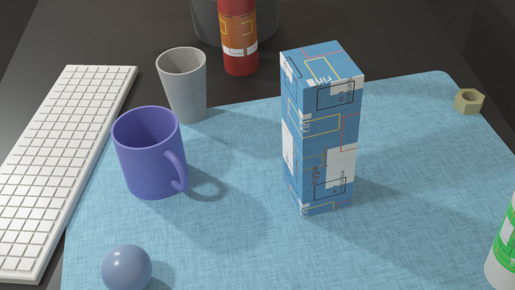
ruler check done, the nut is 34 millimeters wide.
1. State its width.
34 millimeters
